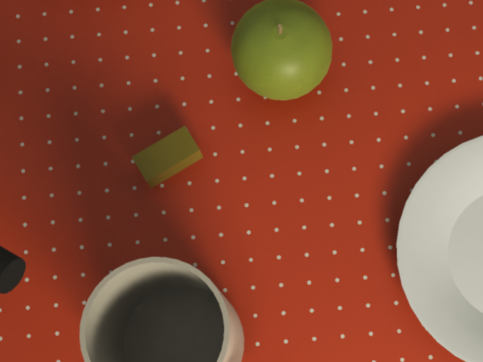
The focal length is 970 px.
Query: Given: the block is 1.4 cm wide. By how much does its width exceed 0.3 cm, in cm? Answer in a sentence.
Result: It works out to 1.1 cm.
